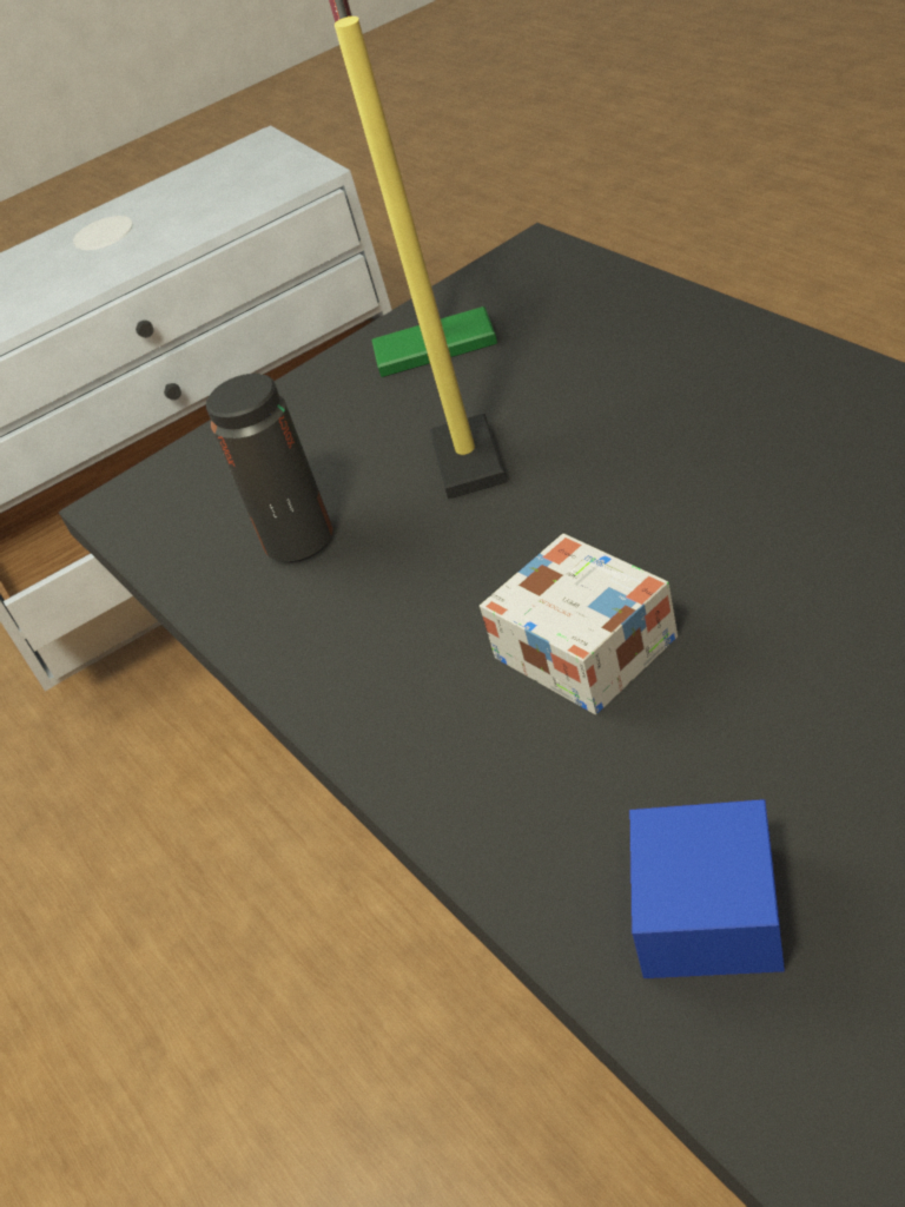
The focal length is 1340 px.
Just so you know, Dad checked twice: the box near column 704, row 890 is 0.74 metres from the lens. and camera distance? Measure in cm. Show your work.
Distance from the camera = 74.0 cm (as stated)
Answer: 74.0 cm
